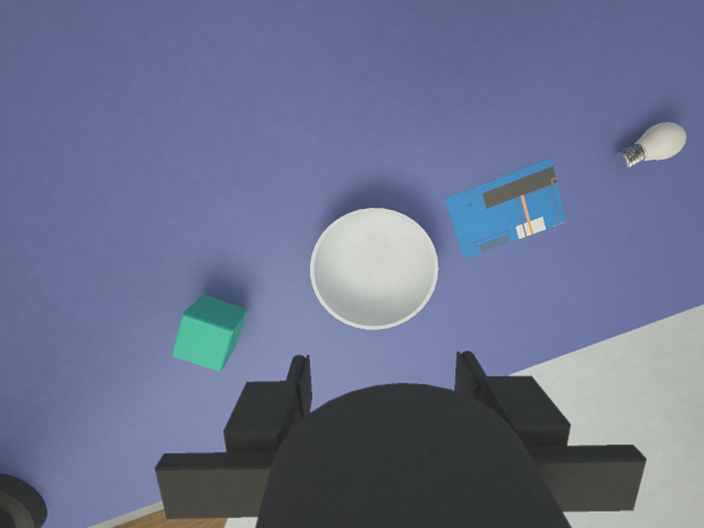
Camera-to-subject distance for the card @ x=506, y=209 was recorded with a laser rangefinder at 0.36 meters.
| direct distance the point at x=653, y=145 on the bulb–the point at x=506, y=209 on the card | 0.129 meters |
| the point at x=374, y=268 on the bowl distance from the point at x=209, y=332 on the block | 0.175 meters |
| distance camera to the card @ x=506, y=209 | 0.36 meters |
